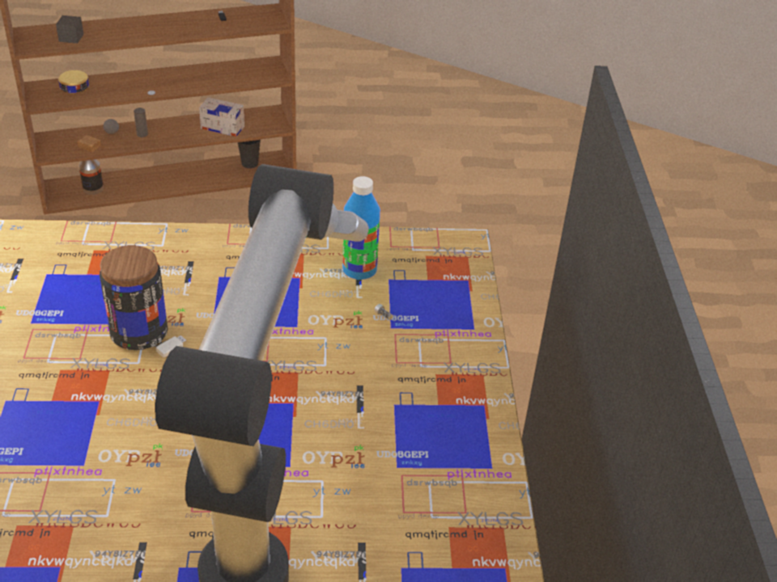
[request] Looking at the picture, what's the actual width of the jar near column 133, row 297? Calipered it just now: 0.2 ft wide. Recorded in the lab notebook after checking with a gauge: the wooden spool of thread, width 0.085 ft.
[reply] 0.2 ft
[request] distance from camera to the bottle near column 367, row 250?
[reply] The depth is 4 ft.
